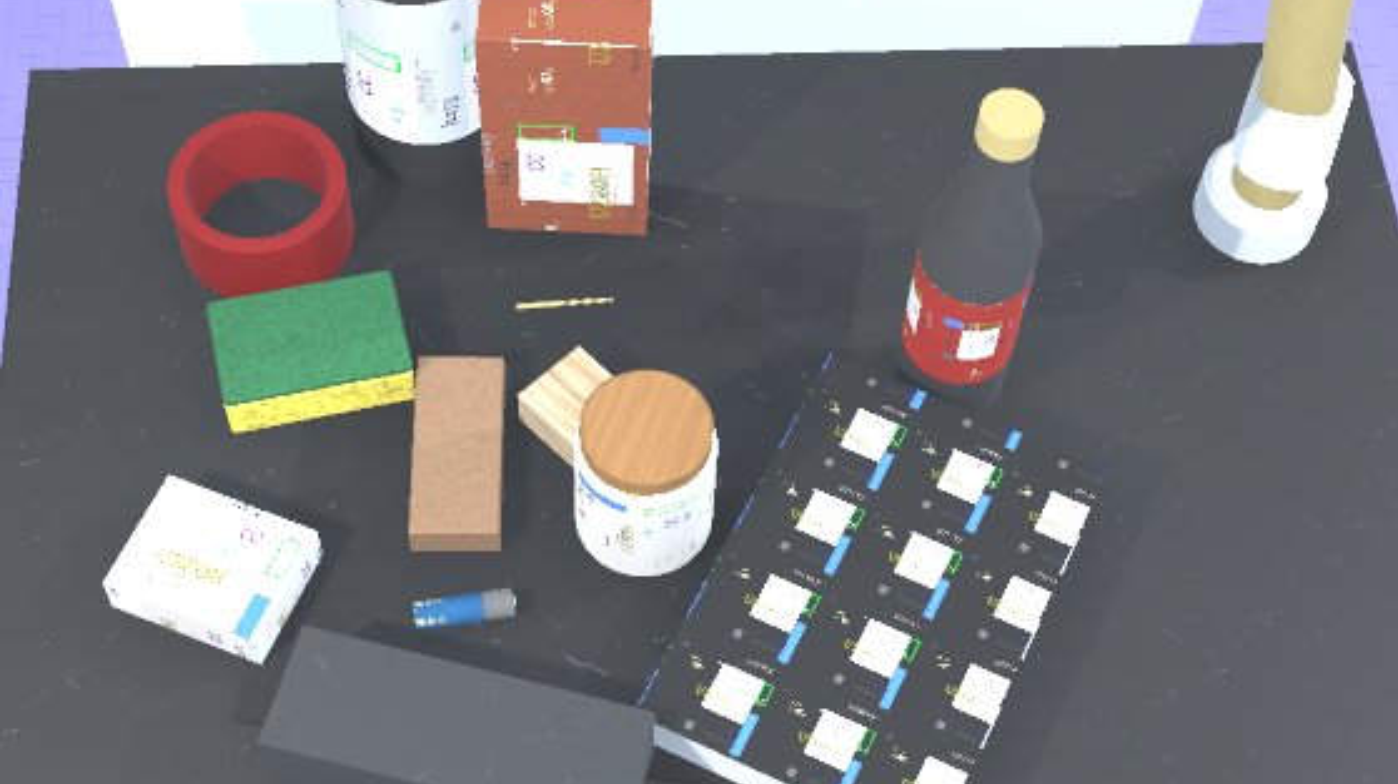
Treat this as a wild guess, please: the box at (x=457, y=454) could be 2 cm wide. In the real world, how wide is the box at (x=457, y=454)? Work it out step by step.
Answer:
Distance ≈ 120.4 cm
Edges: (414, 453), (501, 456)
Apparent size = √((501 - 414)² + (456 - 453)²) = 87 px
Focal length ≈ 2320 px
Real size = distance × apparent size / focal length = 120.4 × 87 / 2320 = 4.5 cm
